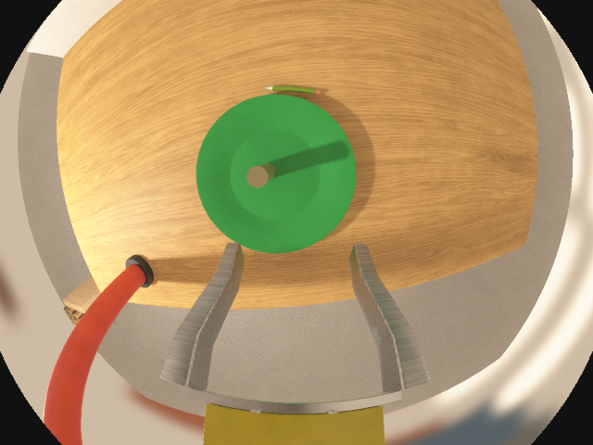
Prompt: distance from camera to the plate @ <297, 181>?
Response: 33.1cm

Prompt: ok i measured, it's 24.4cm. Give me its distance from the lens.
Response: 24.4cm

